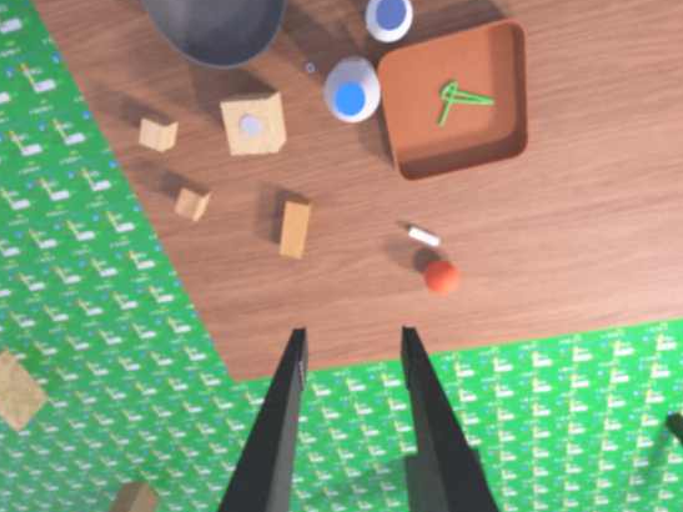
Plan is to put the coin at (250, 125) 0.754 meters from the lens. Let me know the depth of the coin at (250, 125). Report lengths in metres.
0.493 meters
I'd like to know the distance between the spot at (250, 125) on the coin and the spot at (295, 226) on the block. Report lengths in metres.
0.177 meters
